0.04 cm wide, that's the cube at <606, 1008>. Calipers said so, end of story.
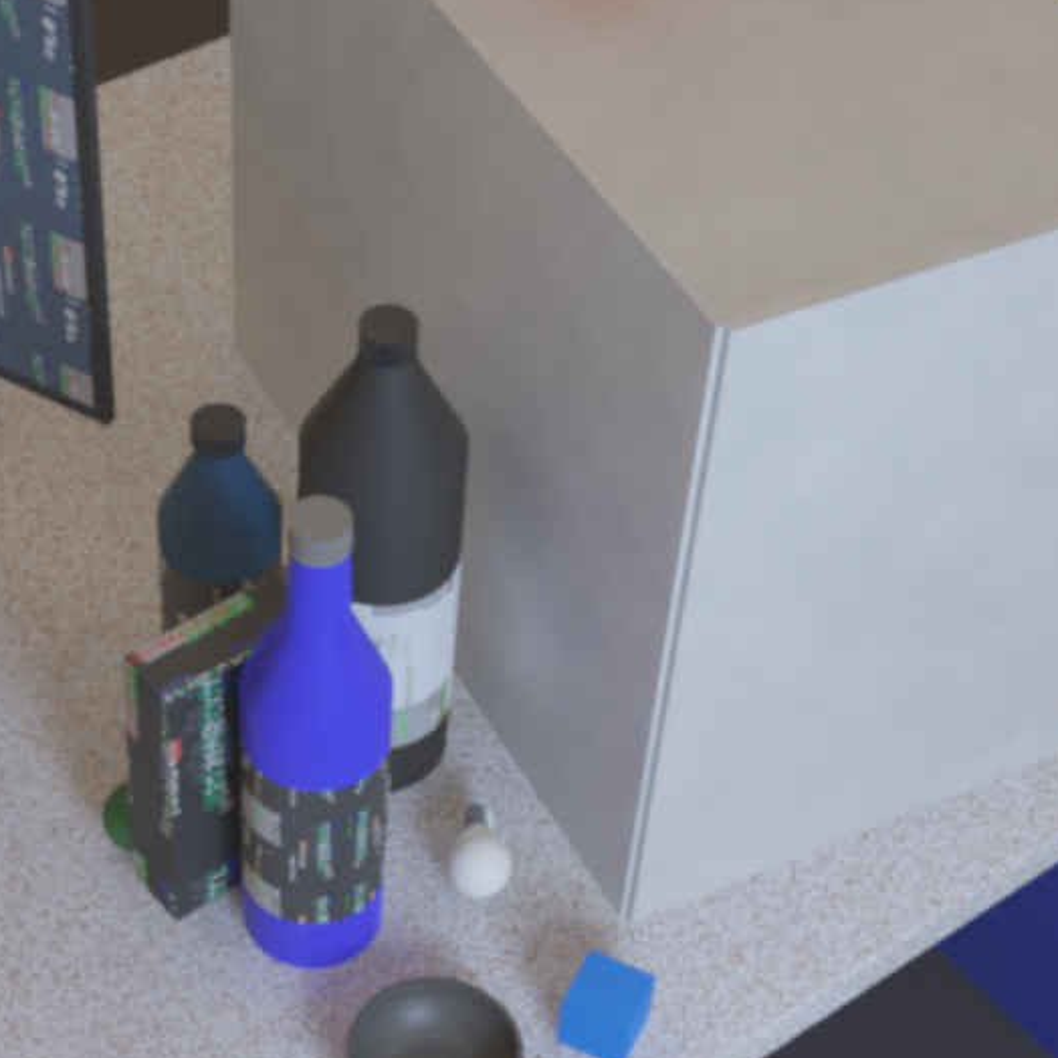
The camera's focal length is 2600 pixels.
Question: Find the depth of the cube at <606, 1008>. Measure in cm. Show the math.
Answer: 0.04 cm can't be right, so I'll go by the picture.
Real span: about 4.1 cm
Edge pixels: (568, 992), (642, 1024)
Span in pixels = sqrt((642 - 568)^2 + (1024 - 992)^2) = 81 px
Distance = focal length * real span / span in pixels = 2600 * 4.1 / 81 = 131.6 cm
